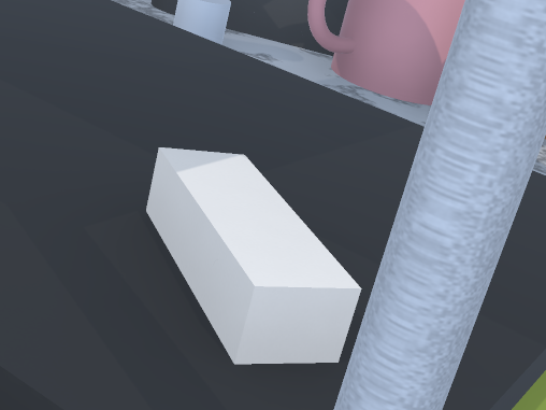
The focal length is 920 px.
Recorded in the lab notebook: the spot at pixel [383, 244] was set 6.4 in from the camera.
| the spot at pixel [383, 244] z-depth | 6.4 in |
